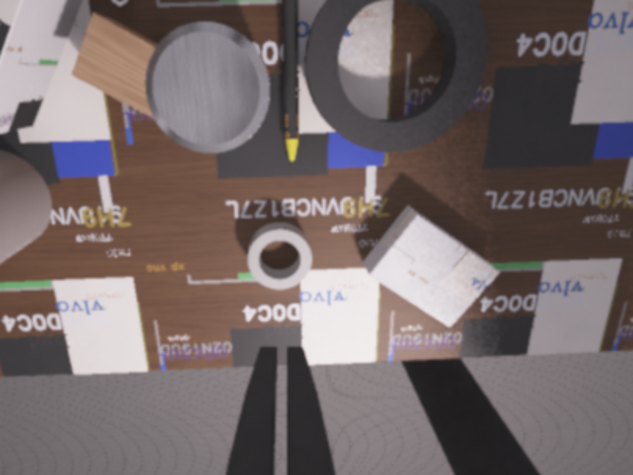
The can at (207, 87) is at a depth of 19.2 cm.
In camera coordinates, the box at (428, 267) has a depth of 35.1 cm.
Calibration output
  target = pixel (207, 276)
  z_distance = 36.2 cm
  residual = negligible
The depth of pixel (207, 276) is 36.2 cm.
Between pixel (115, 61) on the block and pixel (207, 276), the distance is 16.8 cm.
